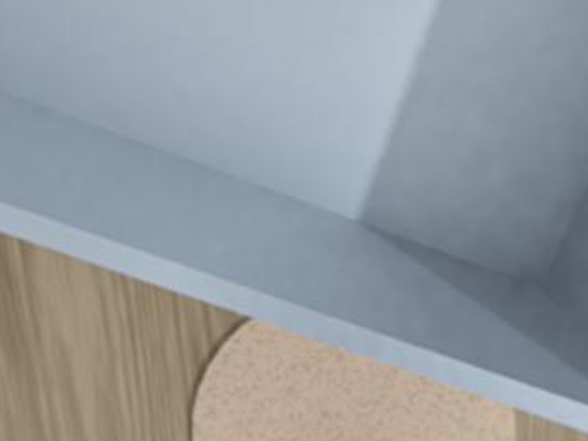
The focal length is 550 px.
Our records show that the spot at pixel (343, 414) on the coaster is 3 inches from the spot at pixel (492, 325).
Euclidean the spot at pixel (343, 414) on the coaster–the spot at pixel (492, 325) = 3 inches.
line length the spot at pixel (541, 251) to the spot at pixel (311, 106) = 2.9 inches.
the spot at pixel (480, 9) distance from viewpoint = 5.3 inches.
